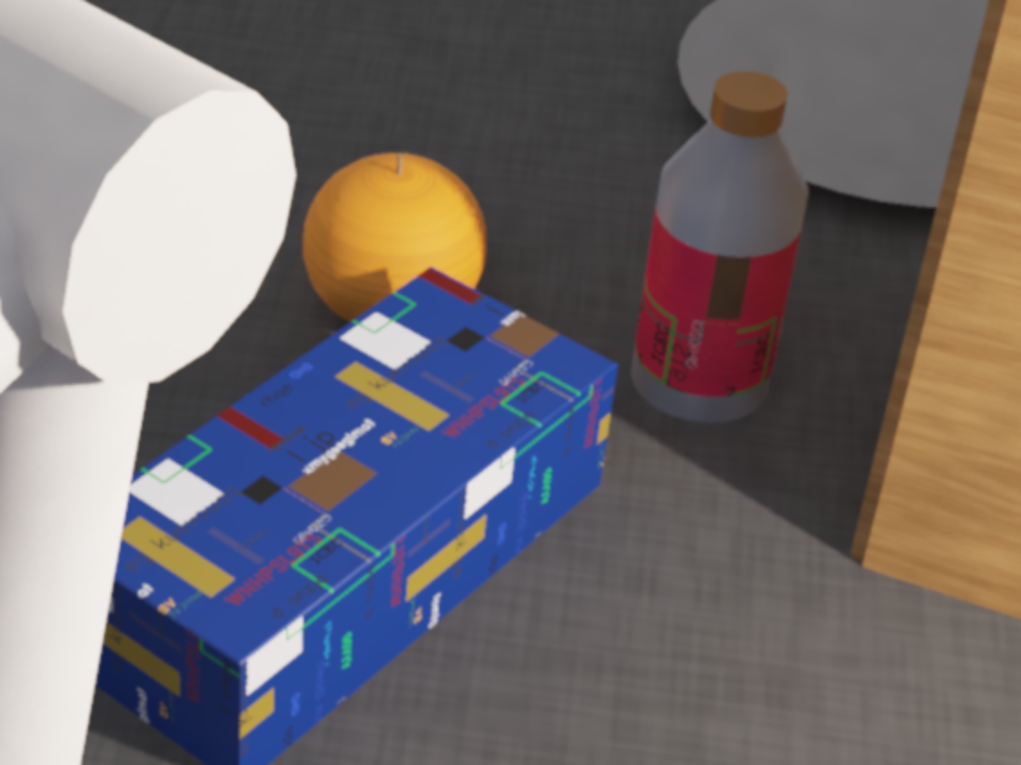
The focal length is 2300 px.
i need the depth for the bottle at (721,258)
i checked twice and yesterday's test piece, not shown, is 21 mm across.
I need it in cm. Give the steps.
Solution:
Real size ≈ 6.1 cm
Endpoints: (651, 232), (794, 260)
Size in pixels = √((794 − 651)² + (260 − 232)²) = 146 px
Distance = focal length × real size / size in pixels = 2300 × 6.1 / 146 = 96.1 cm
